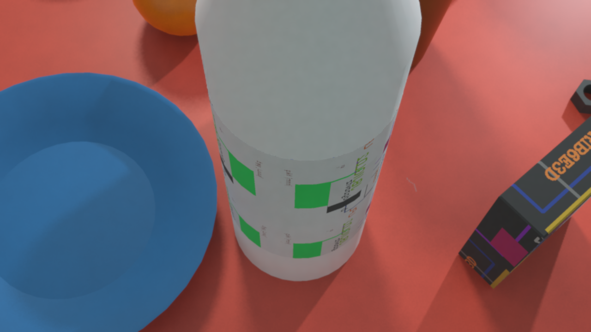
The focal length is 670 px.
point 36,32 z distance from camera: 447 millimeters
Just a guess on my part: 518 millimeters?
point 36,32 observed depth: 447 millimeters
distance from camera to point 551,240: 387 millimeters
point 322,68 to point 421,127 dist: 232 millimeters
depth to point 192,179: 382 millimeters
